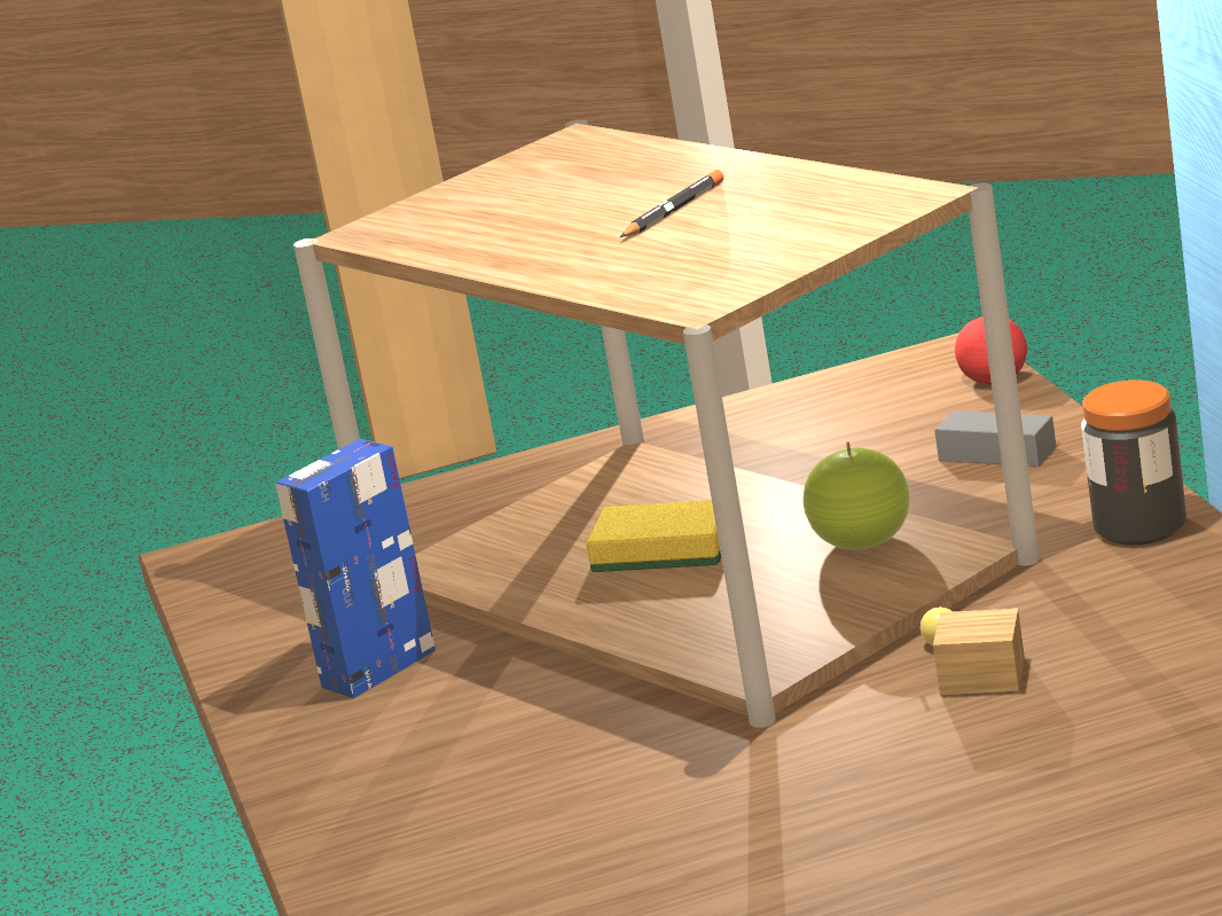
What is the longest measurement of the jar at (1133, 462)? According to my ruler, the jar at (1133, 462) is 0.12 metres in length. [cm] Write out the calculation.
Real size ≈ 12.0 cm (your figure)
So the length is 12.0 cm.
